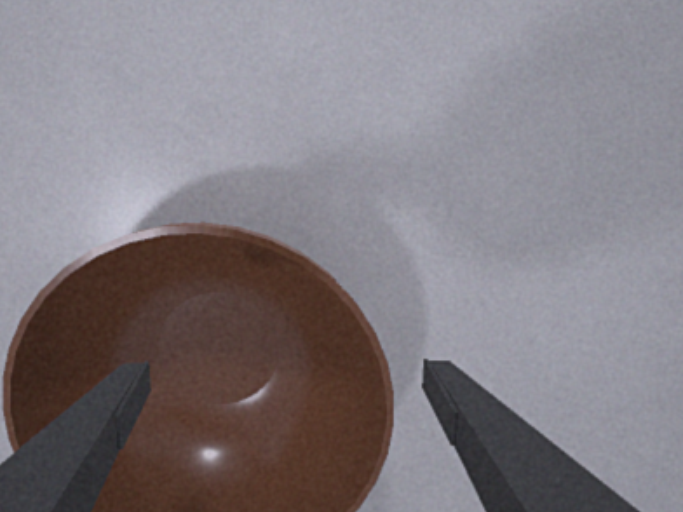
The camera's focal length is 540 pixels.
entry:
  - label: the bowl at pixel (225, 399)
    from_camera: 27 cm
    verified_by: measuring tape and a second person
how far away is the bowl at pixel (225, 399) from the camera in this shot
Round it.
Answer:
27 cm
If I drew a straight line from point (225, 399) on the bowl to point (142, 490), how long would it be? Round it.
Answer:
6 cm
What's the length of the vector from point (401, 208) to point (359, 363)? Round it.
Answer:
8 cm
